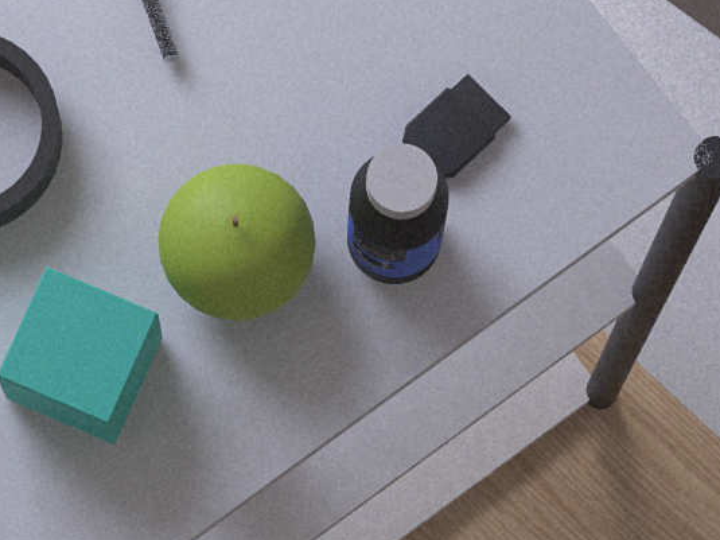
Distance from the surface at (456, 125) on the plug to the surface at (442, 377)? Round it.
30 centimetres
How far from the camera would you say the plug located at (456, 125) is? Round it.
150 centimetres
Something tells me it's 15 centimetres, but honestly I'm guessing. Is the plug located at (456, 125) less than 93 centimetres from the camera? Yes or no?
no
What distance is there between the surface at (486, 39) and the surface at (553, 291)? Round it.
29 centimetres
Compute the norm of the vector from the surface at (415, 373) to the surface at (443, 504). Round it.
57 centimetres
